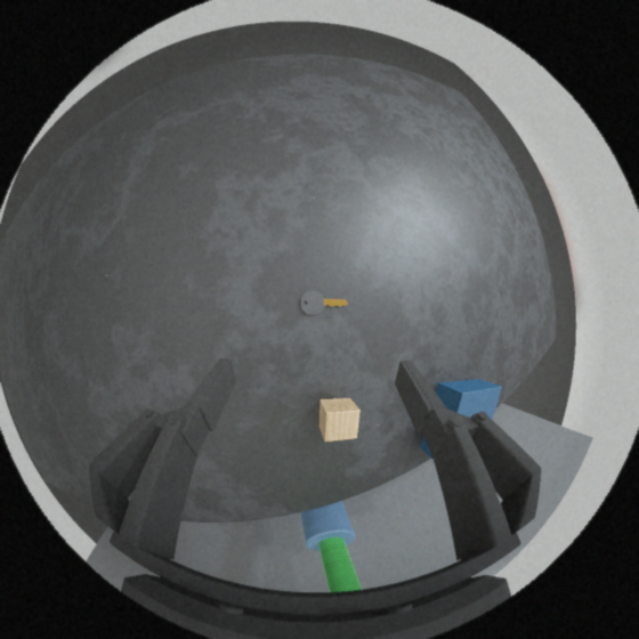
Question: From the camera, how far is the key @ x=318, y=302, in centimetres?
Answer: 21.8 cm

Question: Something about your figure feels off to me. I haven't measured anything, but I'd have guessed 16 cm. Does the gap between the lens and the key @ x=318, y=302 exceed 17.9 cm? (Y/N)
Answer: Y

